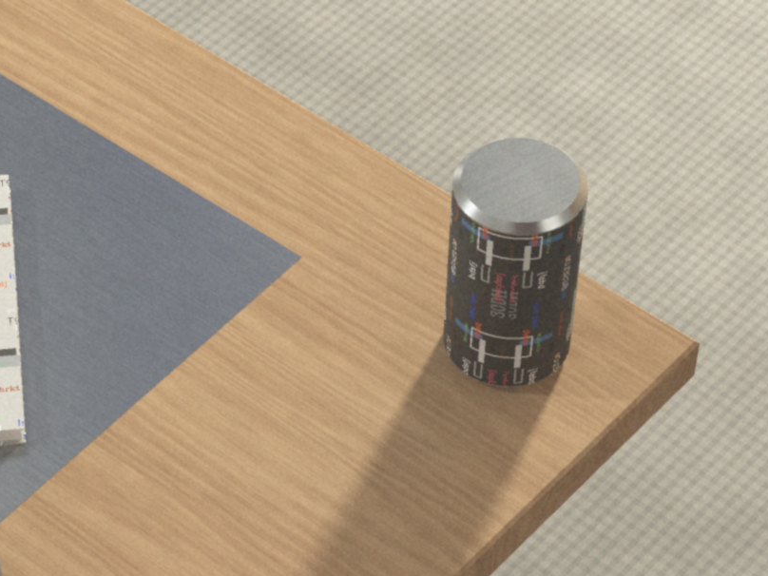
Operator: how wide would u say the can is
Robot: 0.06 m
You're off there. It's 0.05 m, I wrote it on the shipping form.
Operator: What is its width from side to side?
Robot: 0.05 m
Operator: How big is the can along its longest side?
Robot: 0.1 m
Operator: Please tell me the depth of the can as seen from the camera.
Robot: 1 m
